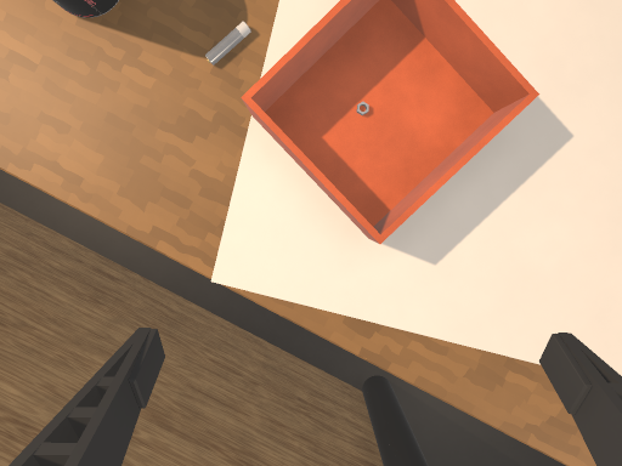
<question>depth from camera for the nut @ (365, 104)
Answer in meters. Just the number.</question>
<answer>0.352</answer>
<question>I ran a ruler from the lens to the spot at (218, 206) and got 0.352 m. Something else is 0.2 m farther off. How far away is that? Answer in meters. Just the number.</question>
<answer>0.552</answer>
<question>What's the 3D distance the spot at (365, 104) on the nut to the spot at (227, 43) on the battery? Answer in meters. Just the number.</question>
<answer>0.124</answer>
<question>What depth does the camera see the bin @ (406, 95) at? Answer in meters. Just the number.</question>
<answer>0.344</answer>
